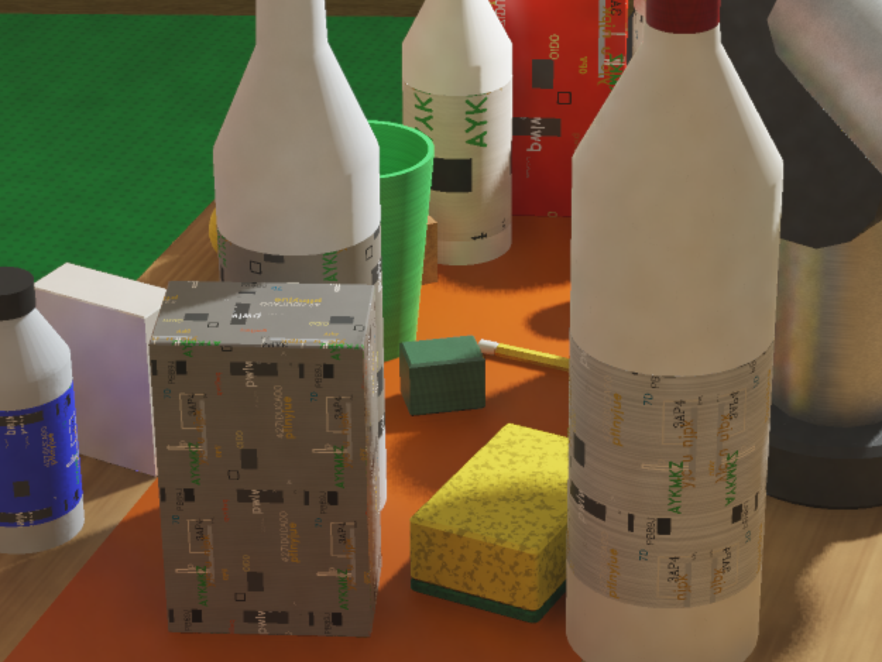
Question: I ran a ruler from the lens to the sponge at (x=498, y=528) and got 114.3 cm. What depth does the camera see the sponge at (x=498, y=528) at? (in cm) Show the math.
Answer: Distance = 114.3 cm (from the question)
Answer: 114.3 cm
